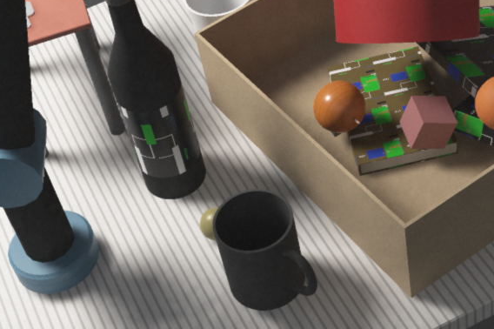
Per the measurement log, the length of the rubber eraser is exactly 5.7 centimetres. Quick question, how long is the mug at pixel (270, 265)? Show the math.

Distance from the camera ≈ 117.4 cm
Edge pixels: (240, 191), (281, 306)
Apparent size = sqrt((281 - 240)^2 + (306 - 191)^2) = 122 px
Focal length ≈ 1100 px
True size = distance from the camera * apparent size / focal length = 117.4 * 122 / 1100 = 13.0 cm
